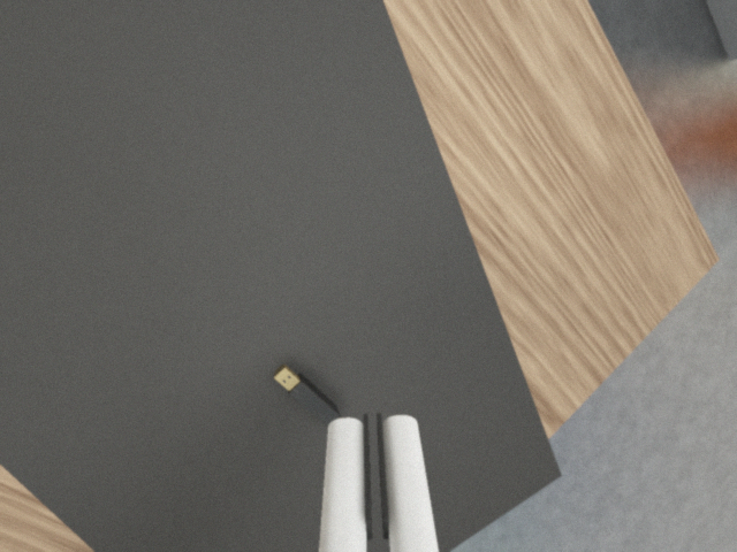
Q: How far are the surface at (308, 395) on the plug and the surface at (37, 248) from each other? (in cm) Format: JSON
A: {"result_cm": 14.6}
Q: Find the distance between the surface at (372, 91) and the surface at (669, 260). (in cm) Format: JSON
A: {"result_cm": 24.9}
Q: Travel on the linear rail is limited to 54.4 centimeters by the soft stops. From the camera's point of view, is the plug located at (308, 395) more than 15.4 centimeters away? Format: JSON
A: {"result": true}
